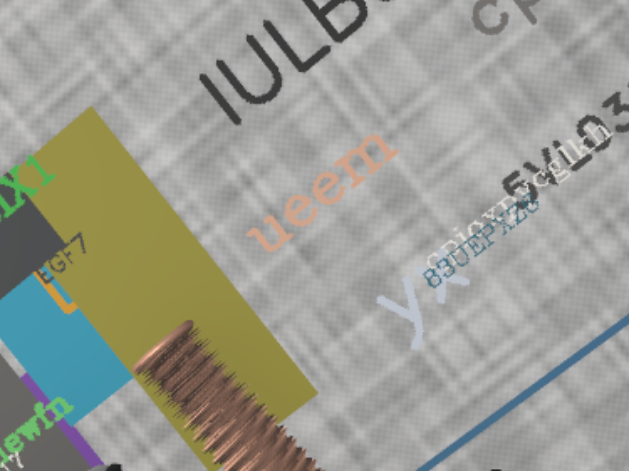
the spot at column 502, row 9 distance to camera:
6 inches
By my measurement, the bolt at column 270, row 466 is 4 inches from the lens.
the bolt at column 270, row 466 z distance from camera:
4 inches
